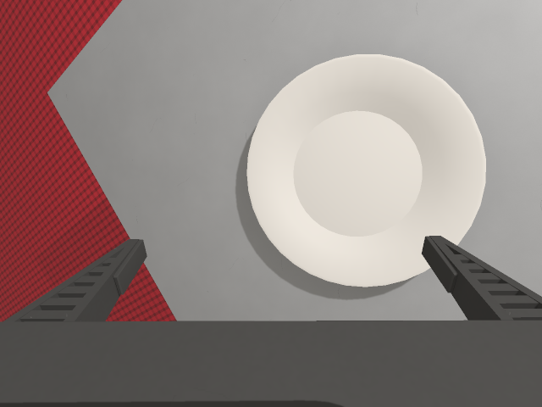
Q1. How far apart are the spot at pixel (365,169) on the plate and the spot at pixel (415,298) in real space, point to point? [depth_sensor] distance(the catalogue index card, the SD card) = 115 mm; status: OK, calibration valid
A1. Approx. 133 mm

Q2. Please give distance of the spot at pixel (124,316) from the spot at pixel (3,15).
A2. Approx. 1434 mm

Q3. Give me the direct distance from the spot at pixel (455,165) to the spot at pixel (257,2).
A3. Approx. 239 mm

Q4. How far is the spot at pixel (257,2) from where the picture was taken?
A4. Approx. 318 mm

